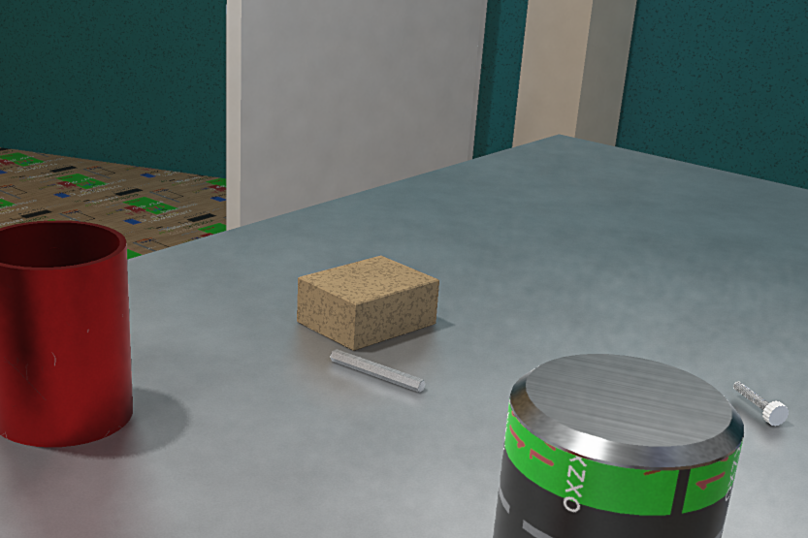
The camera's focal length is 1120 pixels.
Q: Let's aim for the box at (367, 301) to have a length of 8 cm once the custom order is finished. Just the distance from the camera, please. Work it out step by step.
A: Real span ≈ 8.6 cm
Edge pixels: (297, 321), (438, 284)
Span in the image = √((438 − 297)² + (321 − 284)²) = 146 px
Depth = focal length × real span ÷ span in the image = 1120 × 8.6 ÷ 146 = 66.0 cm
